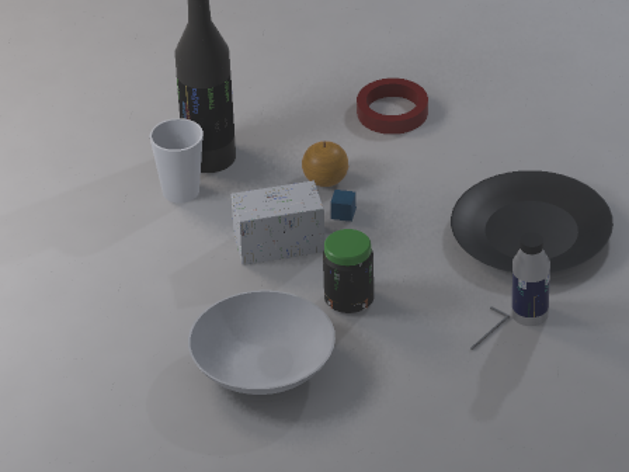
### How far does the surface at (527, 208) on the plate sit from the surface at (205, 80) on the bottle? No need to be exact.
48 cm.

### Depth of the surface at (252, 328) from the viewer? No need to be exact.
361 cm.

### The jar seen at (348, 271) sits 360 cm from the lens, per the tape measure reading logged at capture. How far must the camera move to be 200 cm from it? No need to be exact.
160 cm.

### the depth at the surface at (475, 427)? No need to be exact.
348 cm.

